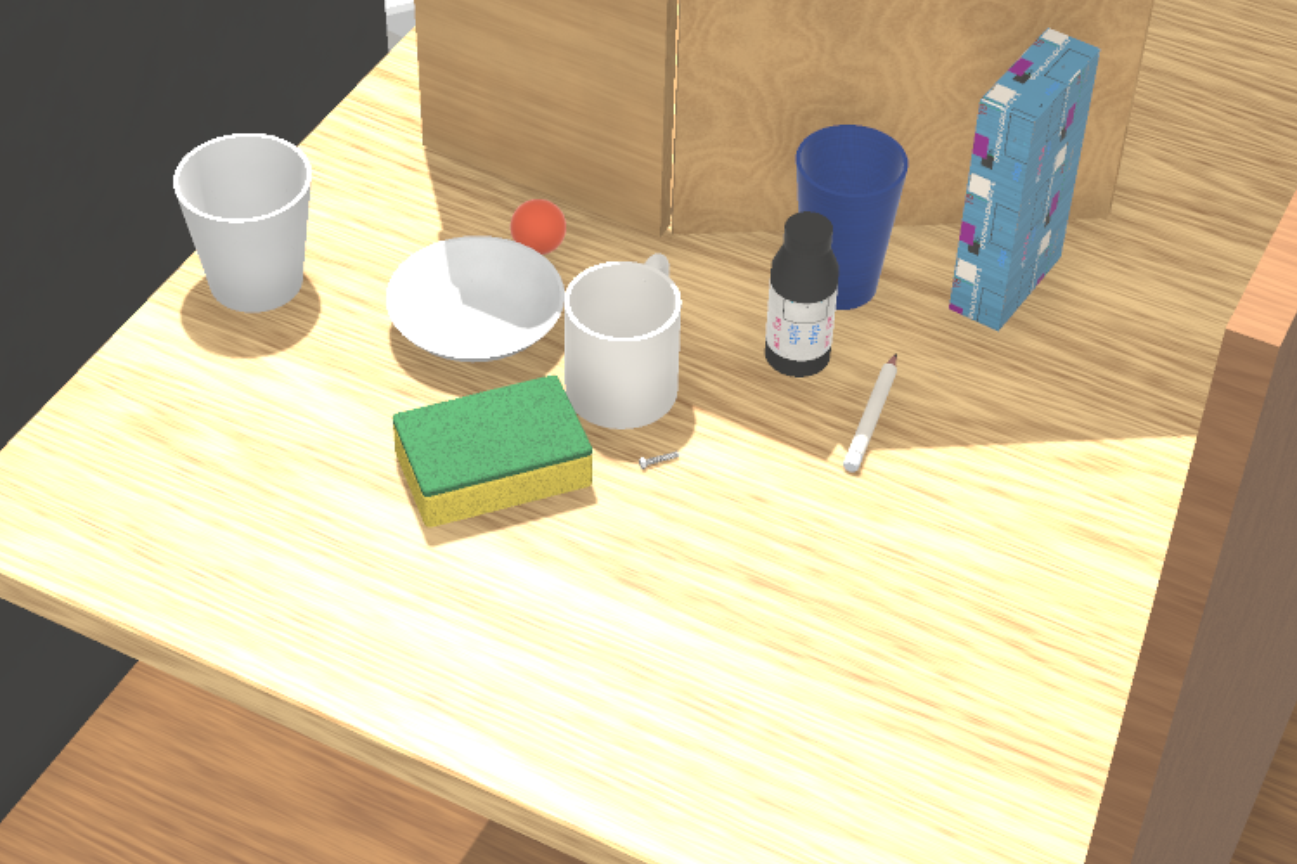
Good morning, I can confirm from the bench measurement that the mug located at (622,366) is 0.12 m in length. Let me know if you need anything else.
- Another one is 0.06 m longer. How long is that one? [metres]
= 0.18
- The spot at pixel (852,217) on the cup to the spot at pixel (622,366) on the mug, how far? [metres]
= 0.21
